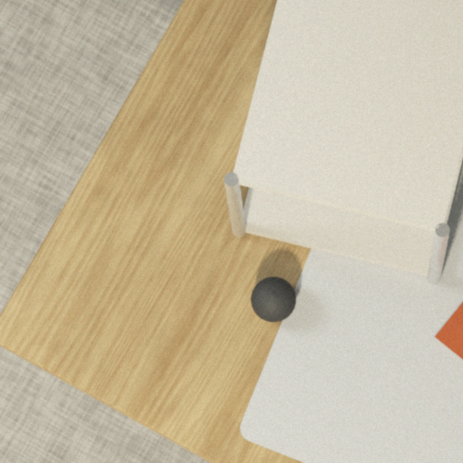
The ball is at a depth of 326 centimetres.
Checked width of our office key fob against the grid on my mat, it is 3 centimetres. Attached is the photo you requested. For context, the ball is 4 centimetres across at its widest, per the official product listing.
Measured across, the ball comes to 4 centimetres.
